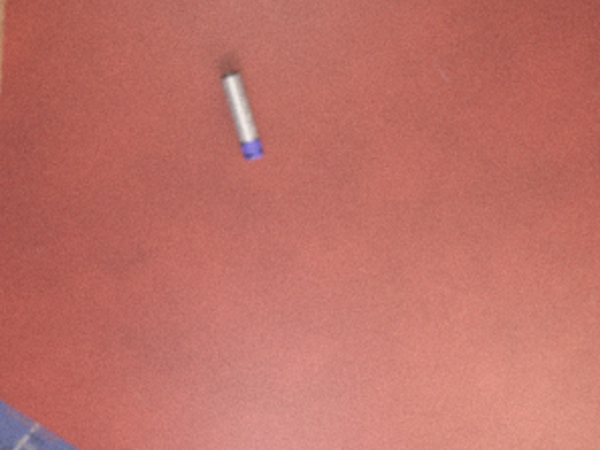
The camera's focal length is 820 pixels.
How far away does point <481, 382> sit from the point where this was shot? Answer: 48.5 cm
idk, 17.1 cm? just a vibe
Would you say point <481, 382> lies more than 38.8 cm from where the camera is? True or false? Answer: true
